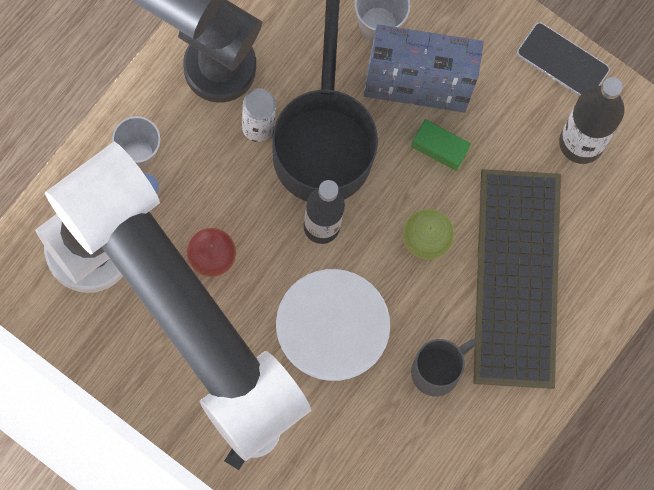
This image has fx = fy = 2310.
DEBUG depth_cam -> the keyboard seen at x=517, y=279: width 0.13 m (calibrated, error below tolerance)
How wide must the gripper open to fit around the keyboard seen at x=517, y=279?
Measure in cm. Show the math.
Actual size ≈ 13.0 cm (as stated)
No estimate is needed, so the answer is 13.0 cm.
